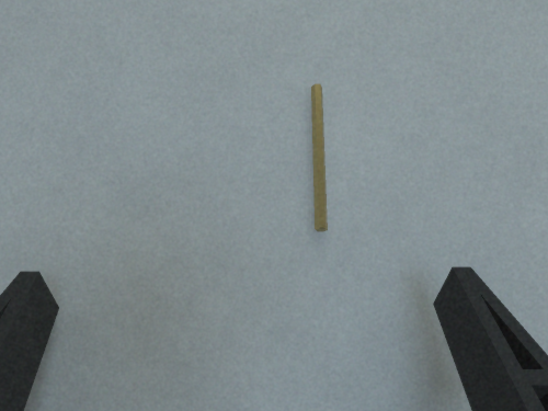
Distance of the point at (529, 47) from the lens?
172mm
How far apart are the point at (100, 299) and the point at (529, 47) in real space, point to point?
186mm
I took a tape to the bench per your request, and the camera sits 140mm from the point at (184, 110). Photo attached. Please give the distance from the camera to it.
140mm
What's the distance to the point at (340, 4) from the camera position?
168mm
